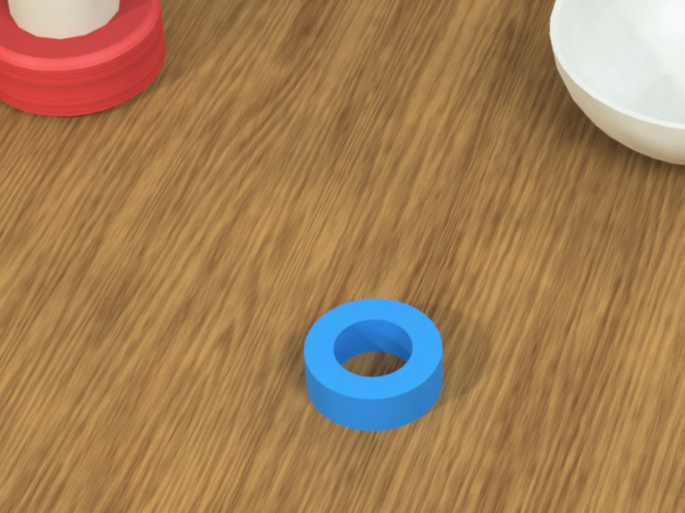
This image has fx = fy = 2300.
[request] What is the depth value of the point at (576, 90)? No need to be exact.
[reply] Around 100cm.
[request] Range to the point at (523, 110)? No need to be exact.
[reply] Around 106cm.
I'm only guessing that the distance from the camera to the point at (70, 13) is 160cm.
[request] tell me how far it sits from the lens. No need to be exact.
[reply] Around 104cm.
